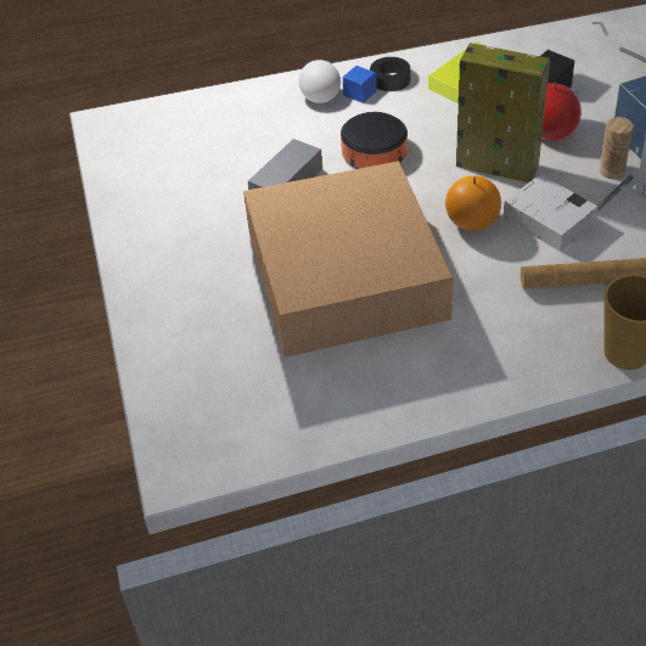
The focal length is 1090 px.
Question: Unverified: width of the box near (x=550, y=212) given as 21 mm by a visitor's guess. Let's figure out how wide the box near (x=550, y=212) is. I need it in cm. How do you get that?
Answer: Depth ≈ 129.1 cm
Opposite edges: (517, 192), (583, 231)
Span in the image = √((583 - 517)² + (231 - 192)²) = 77 px
Real span = depth × span in the image / focal length = 129.1 × 77 / 1090 = 9.1 cm
